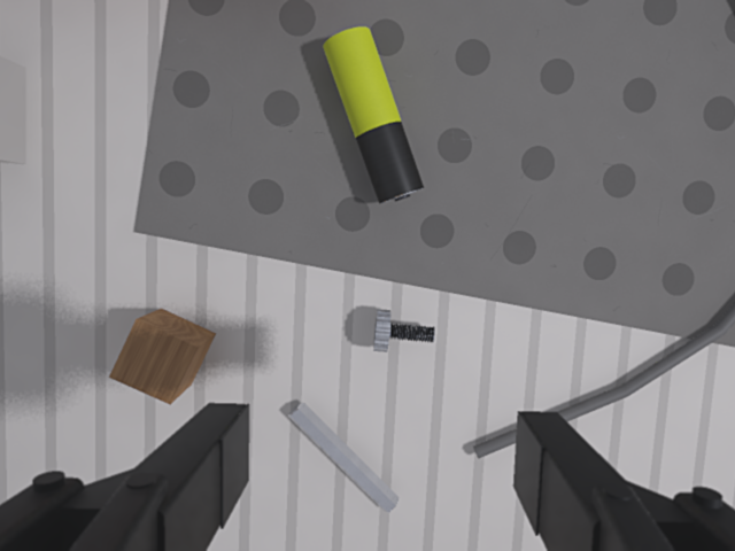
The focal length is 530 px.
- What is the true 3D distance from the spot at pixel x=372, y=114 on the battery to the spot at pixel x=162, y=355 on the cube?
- about 13.1 cm
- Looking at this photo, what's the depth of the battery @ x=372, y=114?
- about 21.7 cm
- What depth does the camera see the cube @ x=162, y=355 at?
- about 22.3 cm
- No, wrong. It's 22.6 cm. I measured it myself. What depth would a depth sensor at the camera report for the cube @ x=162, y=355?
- 22.6 cm
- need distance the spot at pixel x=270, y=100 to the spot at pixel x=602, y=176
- about 15.8 cm
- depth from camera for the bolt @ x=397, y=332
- about 24 cm
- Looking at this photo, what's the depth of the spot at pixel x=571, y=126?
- about 24.2 cm
